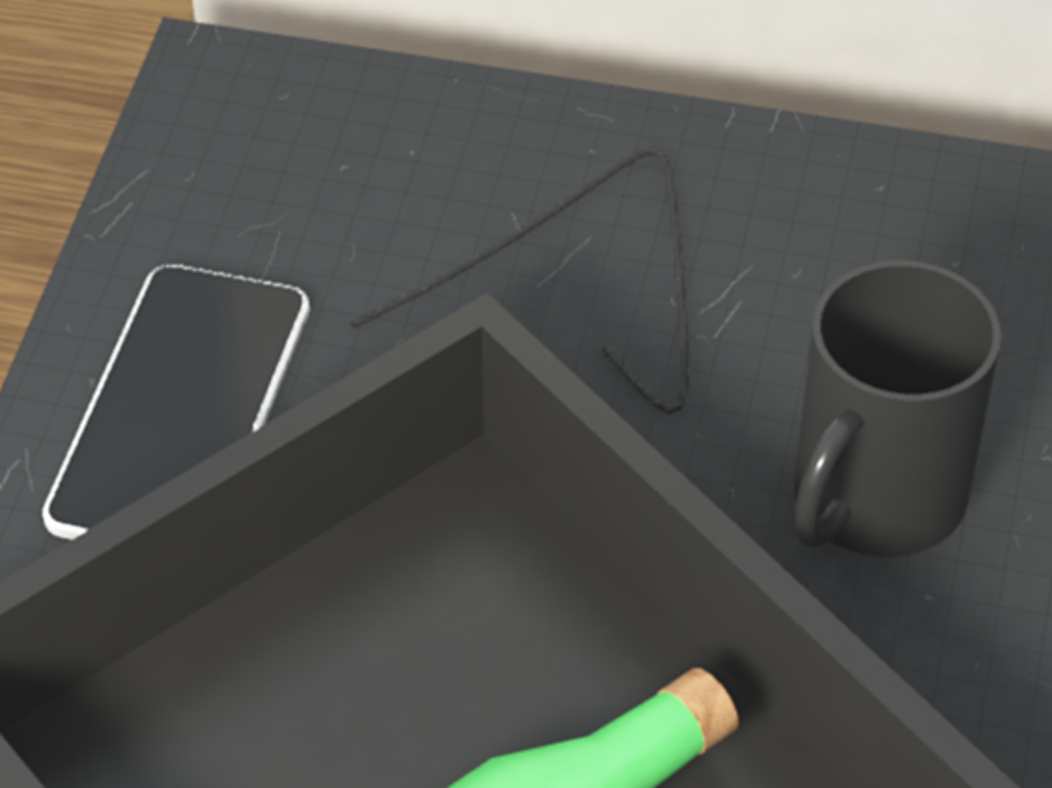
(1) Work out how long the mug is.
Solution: 0.126 m
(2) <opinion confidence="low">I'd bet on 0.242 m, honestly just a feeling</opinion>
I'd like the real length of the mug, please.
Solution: 0.126 m
